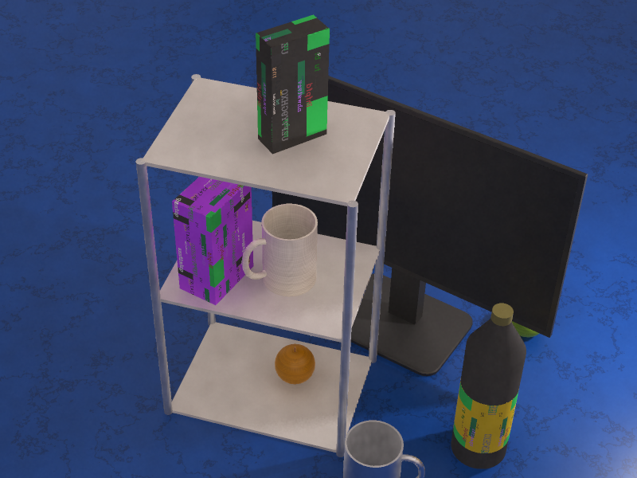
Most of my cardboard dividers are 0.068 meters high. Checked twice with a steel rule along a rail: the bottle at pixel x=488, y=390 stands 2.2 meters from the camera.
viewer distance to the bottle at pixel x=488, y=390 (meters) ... 2.2
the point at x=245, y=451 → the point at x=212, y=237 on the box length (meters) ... 0.5
